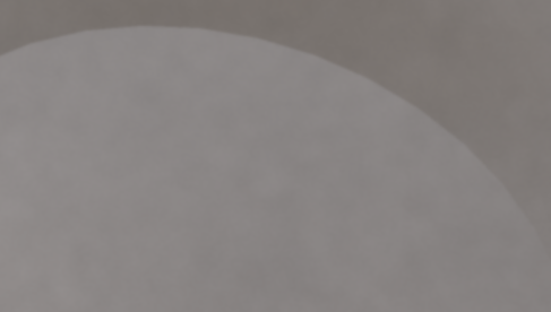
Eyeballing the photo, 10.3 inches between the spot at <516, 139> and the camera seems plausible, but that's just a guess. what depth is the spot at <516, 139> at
20.7 inches
